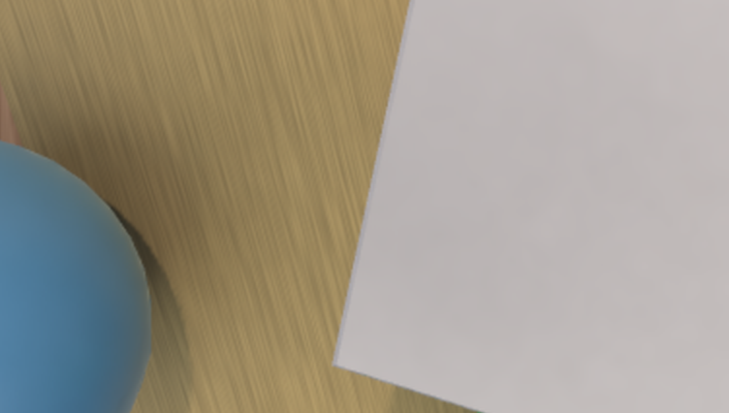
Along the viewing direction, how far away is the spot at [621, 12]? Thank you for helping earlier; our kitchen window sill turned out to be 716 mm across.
139 mm
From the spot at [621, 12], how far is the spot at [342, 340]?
61 mm
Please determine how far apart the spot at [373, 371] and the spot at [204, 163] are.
71 mm
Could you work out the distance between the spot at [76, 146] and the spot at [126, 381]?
51 mm
